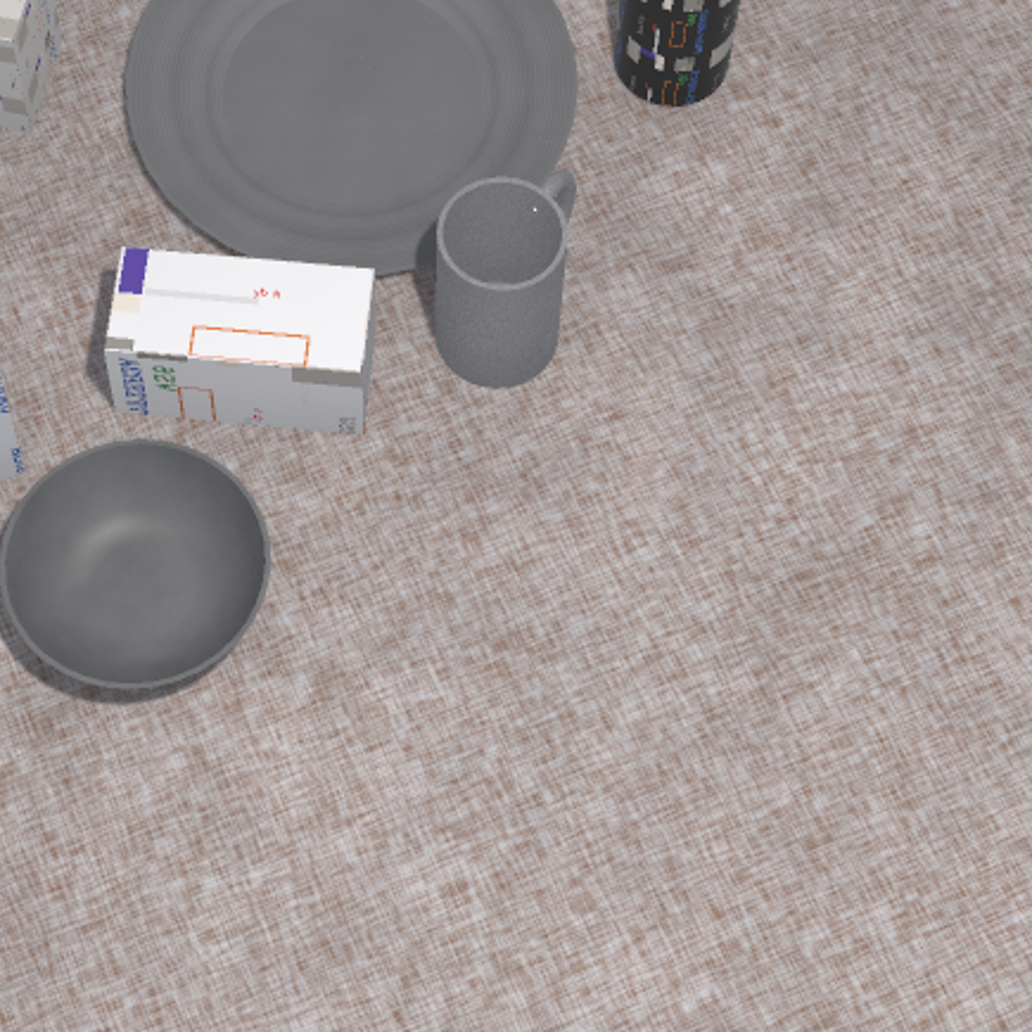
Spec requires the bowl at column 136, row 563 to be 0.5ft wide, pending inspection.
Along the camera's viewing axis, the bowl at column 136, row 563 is 5ft out.
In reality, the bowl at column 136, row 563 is 0.4ft wide.
